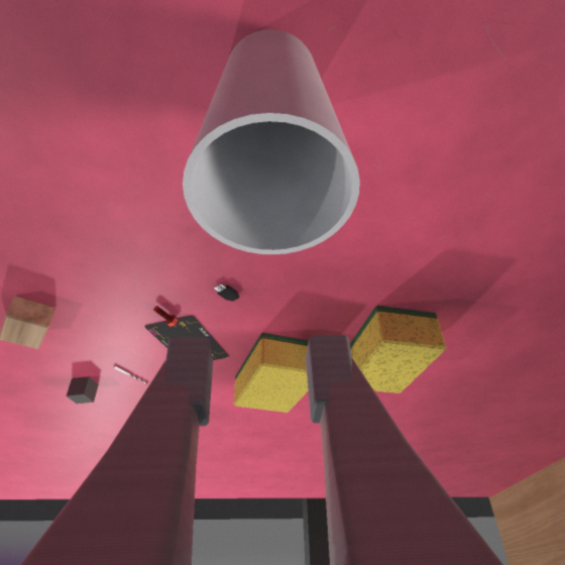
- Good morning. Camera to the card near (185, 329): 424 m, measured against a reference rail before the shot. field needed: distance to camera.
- It looks closer to 424 mm, so I'd double-check that 424 m.
